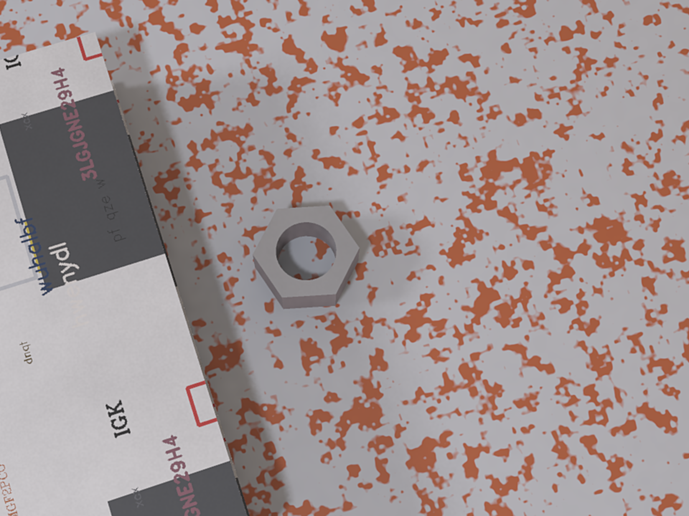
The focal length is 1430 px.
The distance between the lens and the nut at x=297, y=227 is 403 millimetres.
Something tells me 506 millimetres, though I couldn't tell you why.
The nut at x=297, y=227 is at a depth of 403 millimetres.
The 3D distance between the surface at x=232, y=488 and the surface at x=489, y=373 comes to 86 millimetres.
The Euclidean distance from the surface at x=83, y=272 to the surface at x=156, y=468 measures 55 millimetres.
